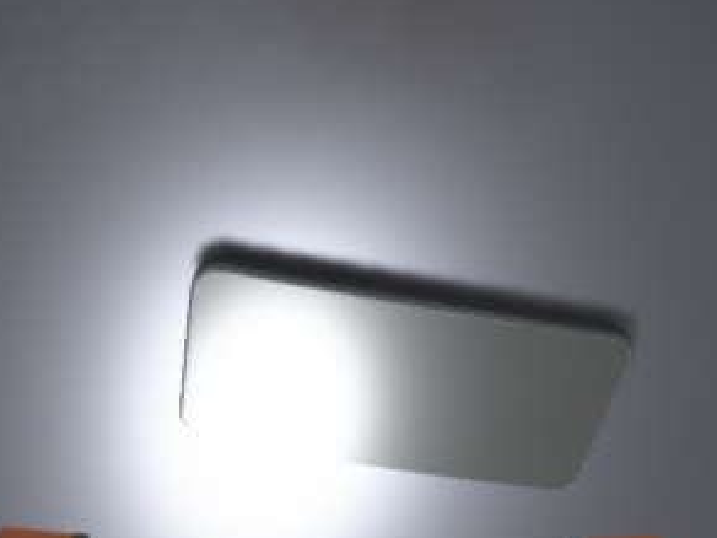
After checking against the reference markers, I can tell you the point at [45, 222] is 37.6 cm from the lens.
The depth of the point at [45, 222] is 37.6 cm.
